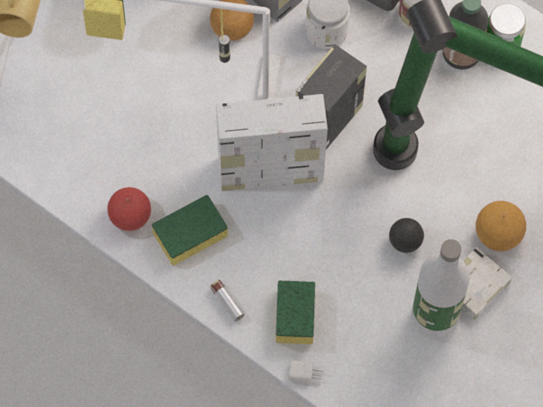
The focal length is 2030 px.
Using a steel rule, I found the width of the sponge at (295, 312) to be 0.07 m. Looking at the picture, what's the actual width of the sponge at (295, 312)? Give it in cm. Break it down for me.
True span = 7.0 cm (your figure)
There's nothing to calculate: the width is 7.0 cm.
